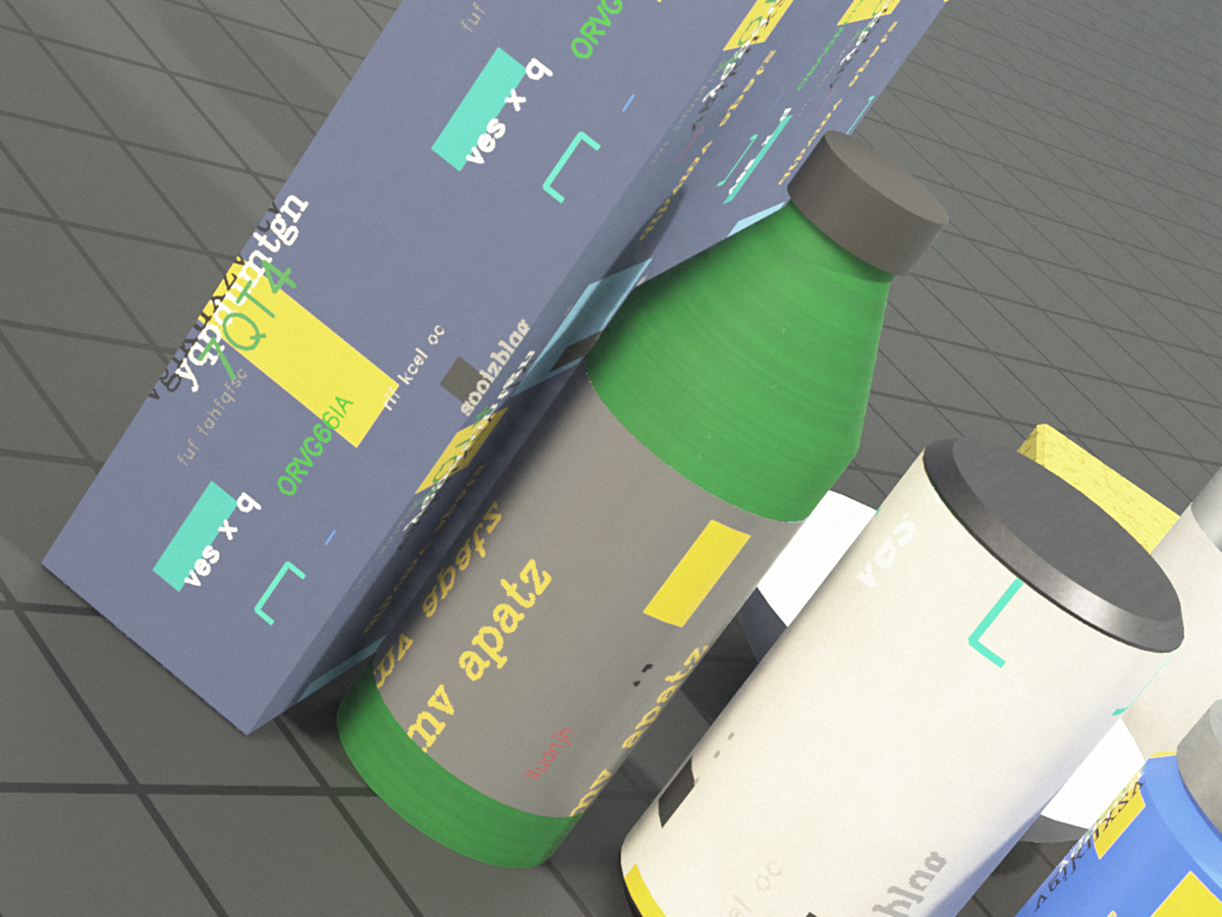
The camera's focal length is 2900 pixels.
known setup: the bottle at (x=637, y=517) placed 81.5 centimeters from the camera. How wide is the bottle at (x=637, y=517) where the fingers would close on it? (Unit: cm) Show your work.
Distance = 81.5 cm (given)
Edge pixels: (545, 412), (763, 576)
Apparent span = sqrt((763 - 545)^2 + (576 - 412)^2) = 273 px
Real span = distance * apparent span / focal length = 81.5 * 273 / 2900 = 7.7 cm
